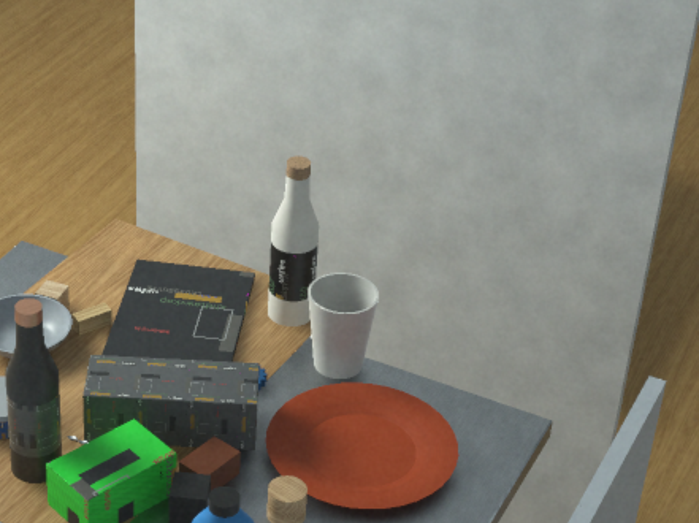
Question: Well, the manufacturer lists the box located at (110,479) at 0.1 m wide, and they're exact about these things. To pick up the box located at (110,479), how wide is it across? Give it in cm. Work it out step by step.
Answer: True span ≈ 10.0 cm (as stated)
There's nothing to calculate: the width is 10.0 cm.
